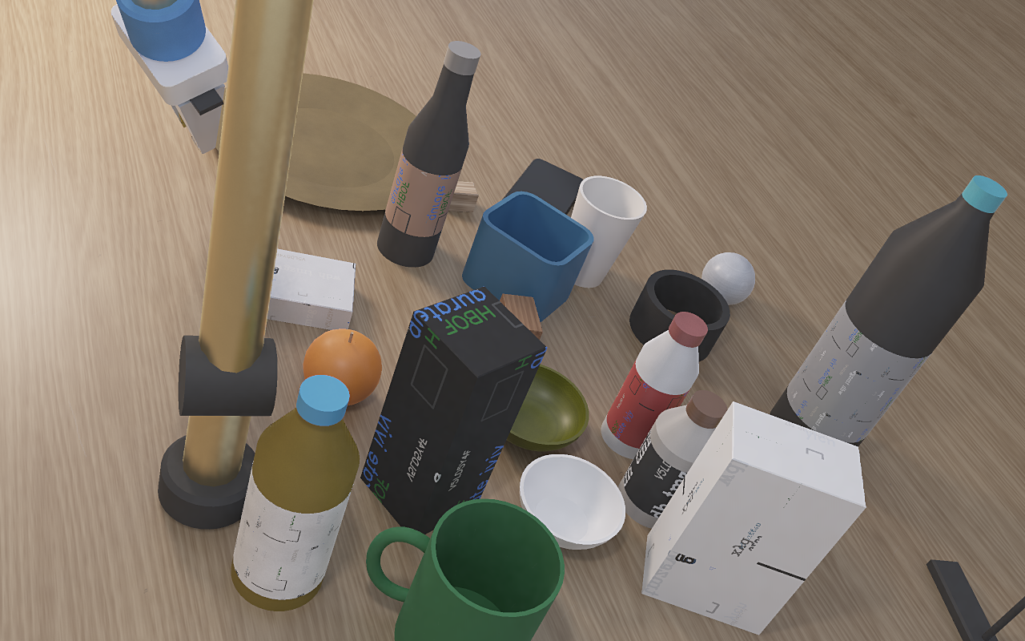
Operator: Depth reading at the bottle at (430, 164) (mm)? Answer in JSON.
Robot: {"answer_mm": 953}
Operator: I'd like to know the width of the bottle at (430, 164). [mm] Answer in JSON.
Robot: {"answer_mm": 58}
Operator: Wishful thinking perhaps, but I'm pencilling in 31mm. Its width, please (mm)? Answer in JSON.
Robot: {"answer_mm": 58}
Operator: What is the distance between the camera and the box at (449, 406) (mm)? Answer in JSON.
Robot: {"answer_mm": 703}
